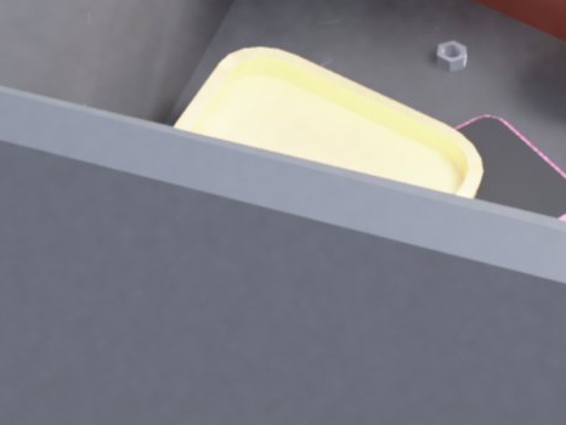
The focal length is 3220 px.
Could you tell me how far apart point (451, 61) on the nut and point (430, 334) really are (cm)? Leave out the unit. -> 53
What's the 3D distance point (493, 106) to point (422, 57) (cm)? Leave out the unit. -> 5
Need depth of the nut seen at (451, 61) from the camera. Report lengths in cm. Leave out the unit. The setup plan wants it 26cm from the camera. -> 147
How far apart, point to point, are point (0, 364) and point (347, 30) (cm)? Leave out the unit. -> 50
